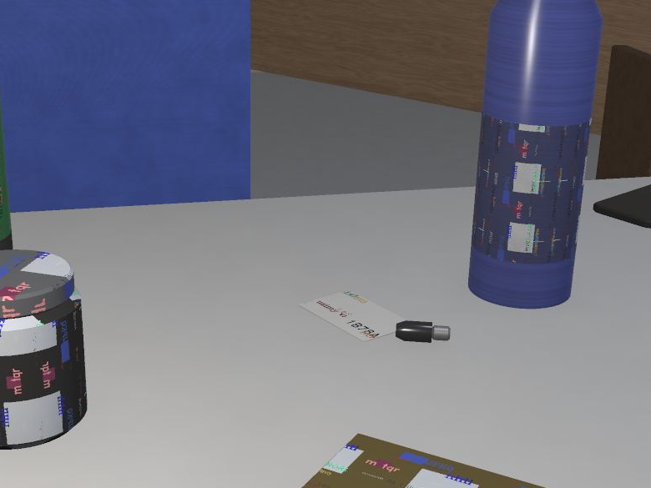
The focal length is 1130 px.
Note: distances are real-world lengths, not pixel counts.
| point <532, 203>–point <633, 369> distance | 15.7 cm. |
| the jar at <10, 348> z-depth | 67.4 cm. |
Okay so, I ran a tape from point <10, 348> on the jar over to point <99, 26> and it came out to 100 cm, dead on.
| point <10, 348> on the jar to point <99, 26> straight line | 100 cm. |
